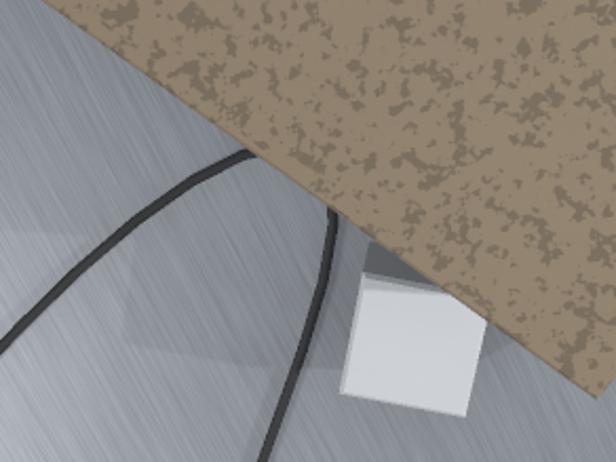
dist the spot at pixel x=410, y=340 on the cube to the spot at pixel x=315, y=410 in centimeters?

5.6 centimetres.

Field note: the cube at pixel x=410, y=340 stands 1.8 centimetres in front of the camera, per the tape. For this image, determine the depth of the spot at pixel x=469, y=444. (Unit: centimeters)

30.4 centimetres.

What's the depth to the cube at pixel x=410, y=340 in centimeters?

I think there's been a mix-up: it looks like 26.2 centimetres, not 1.8 centimetres.

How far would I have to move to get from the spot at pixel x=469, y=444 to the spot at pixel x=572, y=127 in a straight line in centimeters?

14.6 centimetres.

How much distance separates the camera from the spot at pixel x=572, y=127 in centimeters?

18.3 centimetres.

